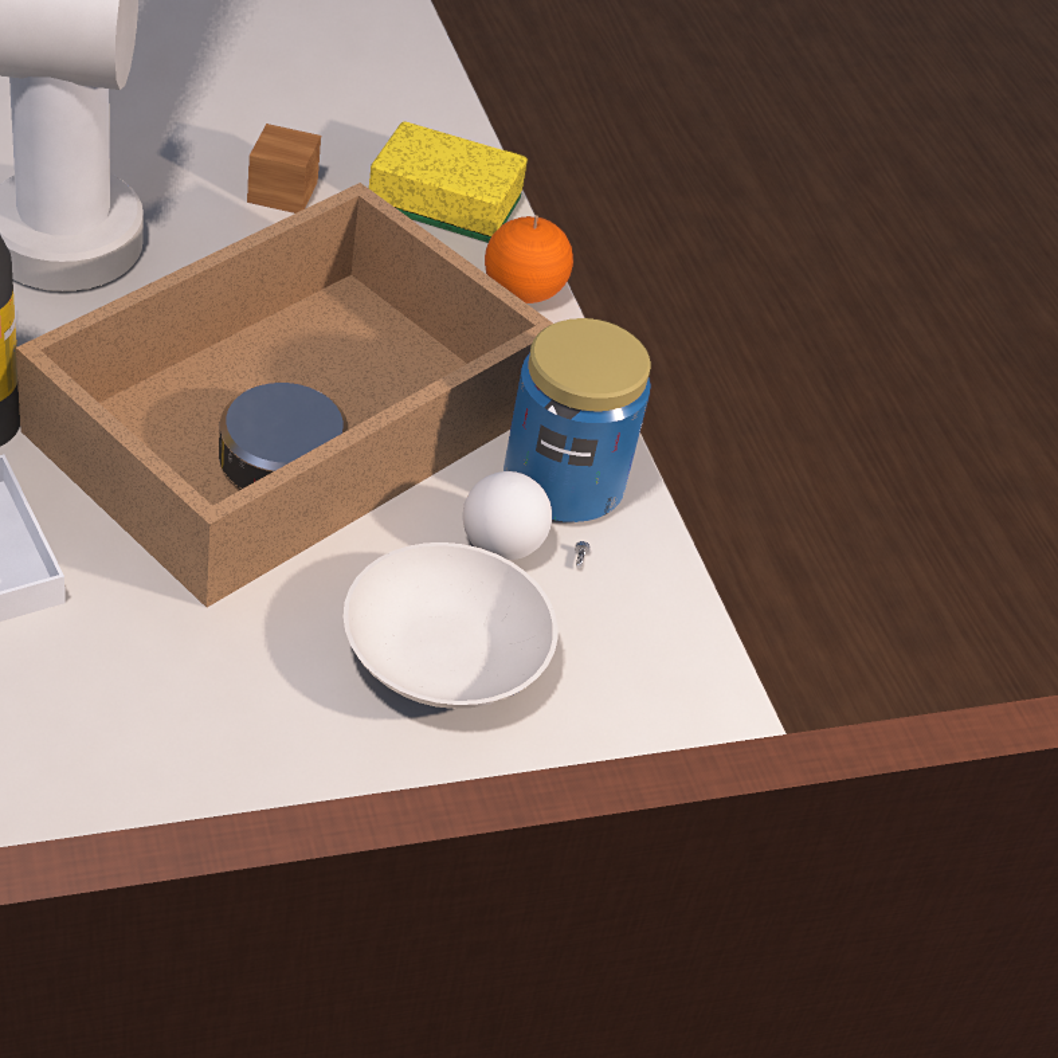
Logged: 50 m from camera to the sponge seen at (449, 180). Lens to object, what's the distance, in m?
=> Roughly 1.5 m. The 50 m figure must have the wrong number or unit.
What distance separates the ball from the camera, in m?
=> 1.24 m
